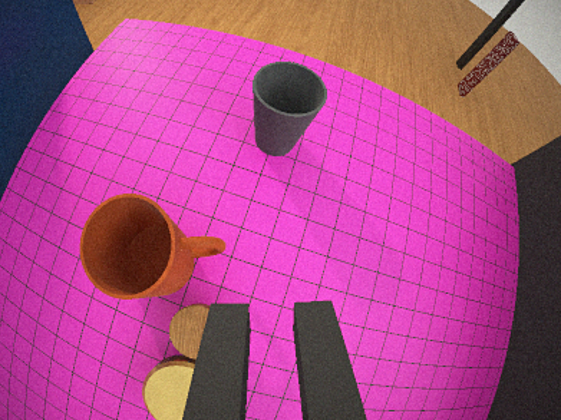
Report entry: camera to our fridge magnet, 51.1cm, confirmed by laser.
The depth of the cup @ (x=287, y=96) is 29.9cm.
